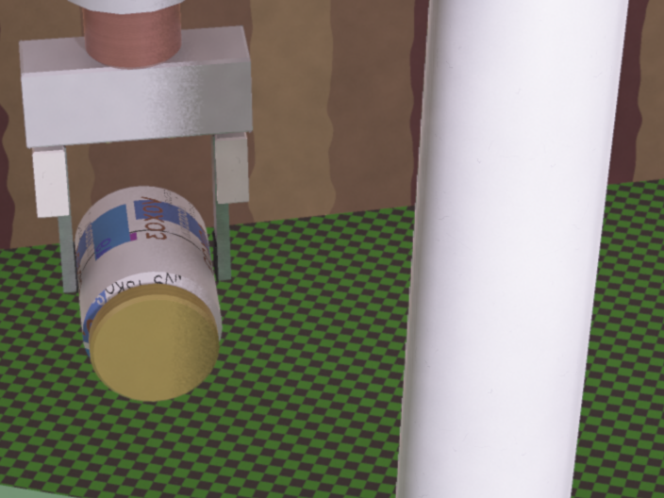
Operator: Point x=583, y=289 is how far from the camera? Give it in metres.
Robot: 1.029 m
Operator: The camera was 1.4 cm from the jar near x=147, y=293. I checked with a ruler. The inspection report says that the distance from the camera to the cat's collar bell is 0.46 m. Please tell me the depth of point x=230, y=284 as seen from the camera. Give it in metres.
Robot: 3.404 m
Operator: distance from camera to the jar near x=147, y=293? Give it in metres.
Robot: Roughly 1.395 m. The 1.4 cm figure must have the wrong number or unit.
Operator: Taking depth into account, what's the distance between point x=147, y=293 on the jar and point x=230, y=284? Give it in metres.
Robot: 2.01 m
